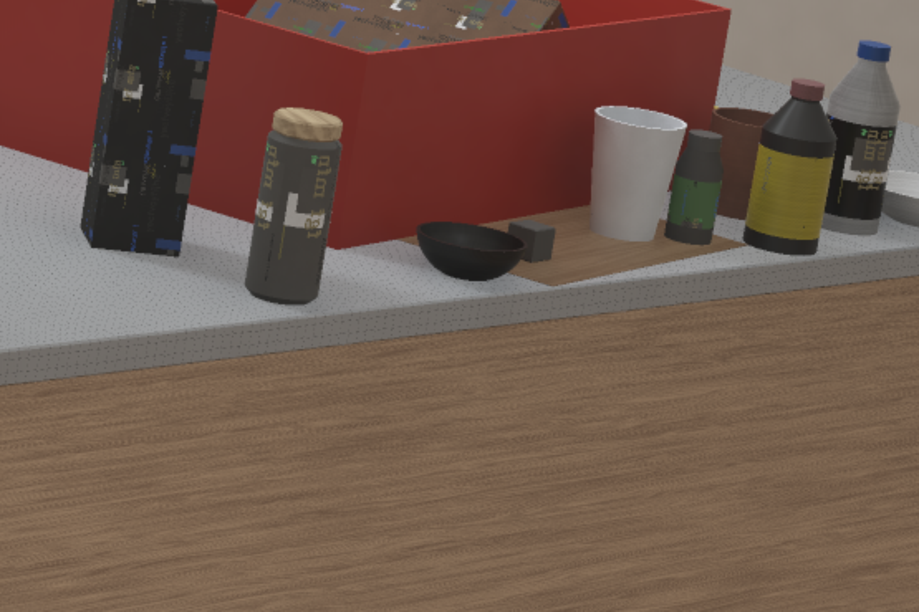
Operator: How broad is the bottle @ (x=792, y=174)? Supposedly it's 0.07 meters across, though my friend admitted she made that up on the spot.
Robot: I'd say 0.06 meters.
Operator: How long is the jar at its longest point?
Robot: About 0.16 meters.
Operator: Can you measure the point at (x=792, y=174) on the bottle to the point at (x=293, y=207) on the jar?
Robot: ~0.65 meters
